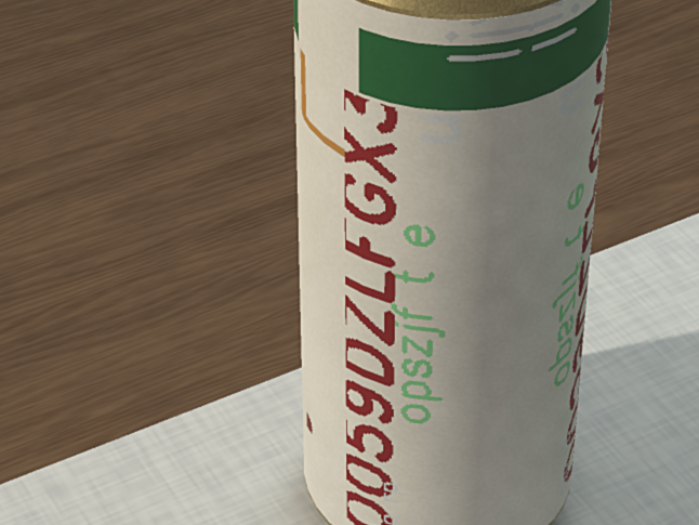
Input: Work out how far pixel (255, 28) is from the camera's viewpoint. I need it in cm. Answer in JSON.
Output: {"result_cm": 217.1}
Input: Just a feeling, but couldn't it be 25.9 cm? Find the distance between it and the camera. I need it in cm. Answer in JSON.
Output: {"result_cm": 217.1}
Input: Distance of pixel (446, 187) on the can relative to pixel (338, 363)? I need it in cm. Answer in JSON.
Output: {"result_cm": 5.1}
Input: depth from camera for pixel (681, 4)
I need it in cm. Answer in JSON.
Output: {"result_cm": 219.9}
